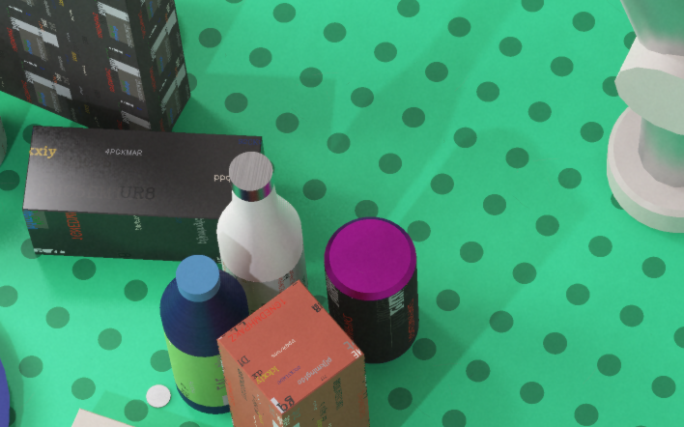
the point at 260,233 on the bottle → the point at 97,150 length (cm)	20
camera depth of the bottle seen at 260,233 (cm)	215
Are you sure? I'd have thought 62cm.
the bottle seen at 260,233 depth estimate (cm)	215
